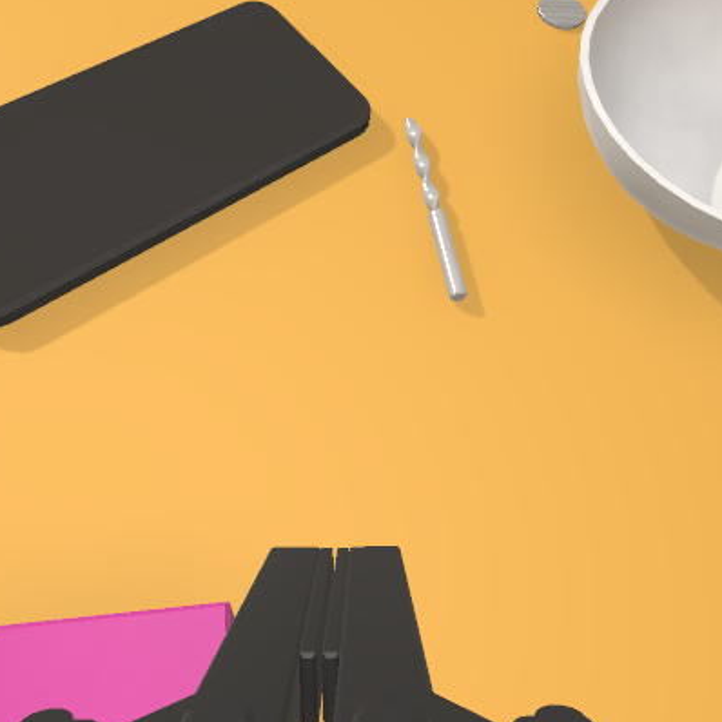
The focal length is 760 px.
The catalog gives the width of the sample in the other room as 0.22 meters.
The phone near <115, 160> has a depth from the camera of 0.256 meters.
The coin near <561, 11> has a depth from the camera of 0.324 meters.
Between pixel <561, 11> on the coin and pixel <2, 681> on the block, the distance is 0.317 meters.
